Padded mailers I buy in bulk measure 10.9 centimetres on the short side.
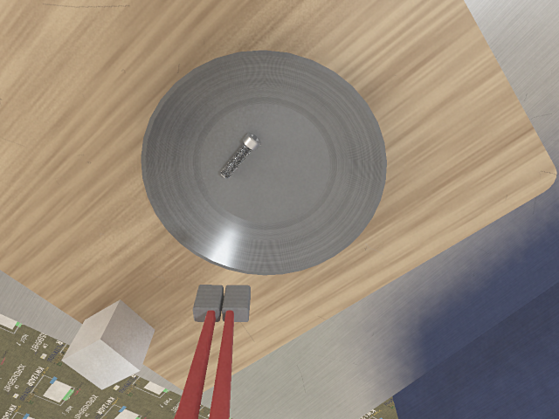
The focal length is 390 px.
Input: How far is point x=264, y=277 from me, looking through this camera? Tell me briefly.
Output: The z-distance from the camera to point x=264, y=277 is 36.1 centimetres.
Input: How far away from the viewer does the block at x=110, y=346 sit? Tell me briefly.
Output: Seen from the camera, the block at x=110, y=346 lies at a depth of 33.9 centimetres.
